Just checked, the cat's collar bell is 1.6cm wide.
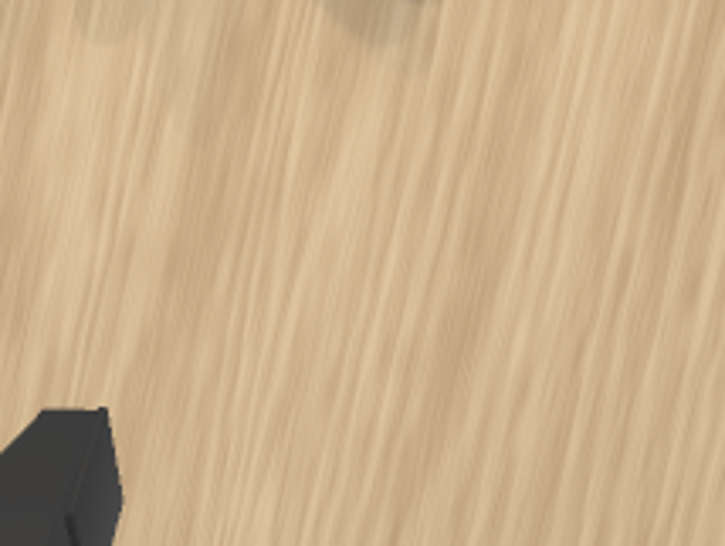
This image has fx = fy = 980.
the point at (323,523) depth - 26cm.
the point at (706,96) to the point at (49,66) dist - 17cm.
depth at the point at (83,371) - 25cm.
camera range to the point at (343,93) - 25cm.
